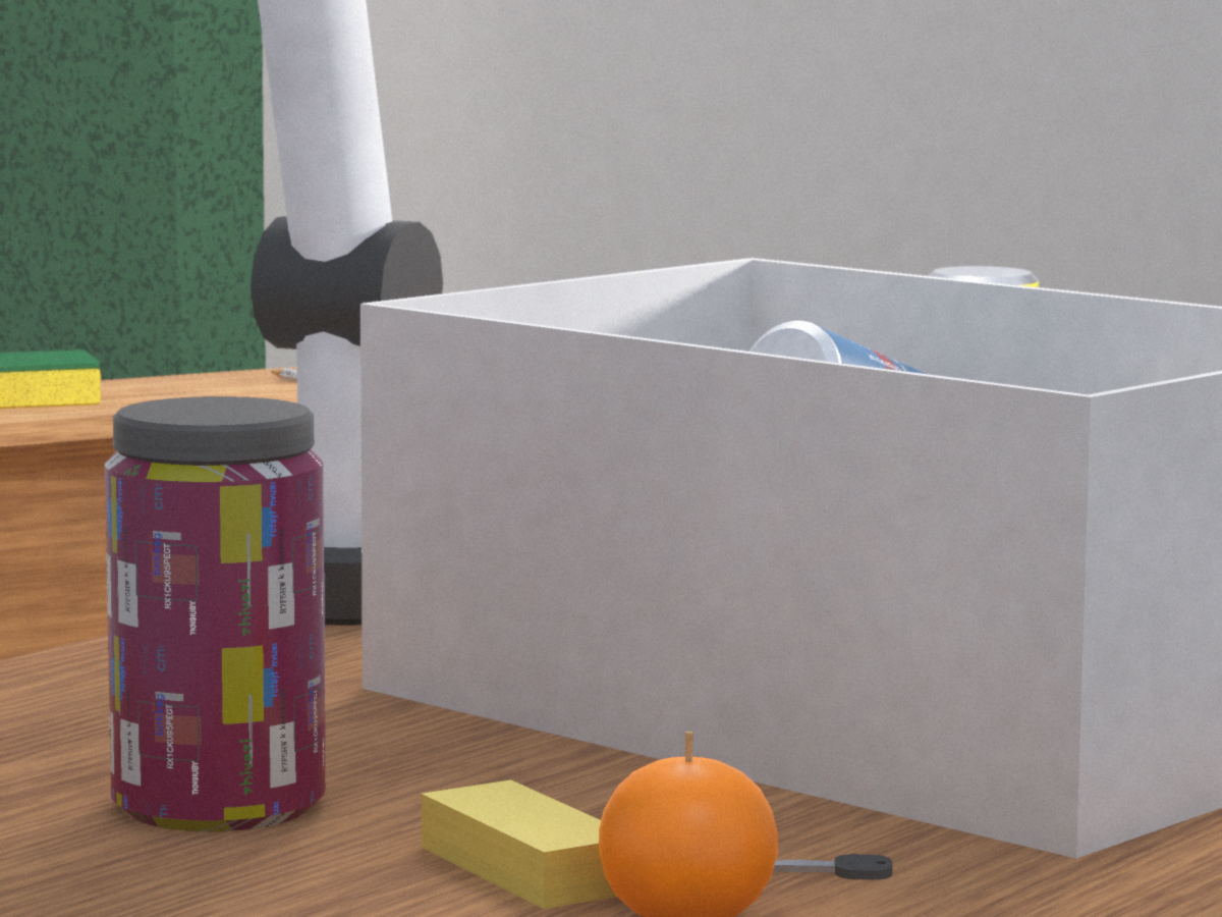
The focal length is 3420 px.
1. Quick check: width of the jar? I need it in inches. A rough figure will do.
3 inches.
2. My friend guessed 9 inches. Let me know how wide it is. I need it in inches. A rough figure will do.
3 inches.
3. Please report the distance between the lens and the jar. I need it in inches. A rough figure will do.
49 inches.
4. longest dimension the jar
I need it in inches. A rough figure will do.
6 inches.
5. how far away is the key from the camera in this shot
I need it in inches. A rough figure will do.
48 inches.
